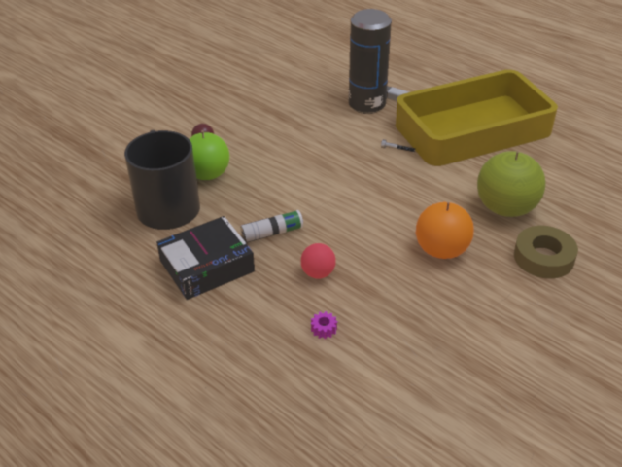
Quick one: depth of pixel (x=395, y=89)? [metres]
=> 1.126m
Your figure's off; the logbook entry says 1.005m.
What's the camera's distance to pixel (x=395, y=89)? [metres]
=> 1.005m
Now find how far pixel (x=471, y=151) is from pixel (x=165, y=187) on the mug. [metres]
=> 0.351m
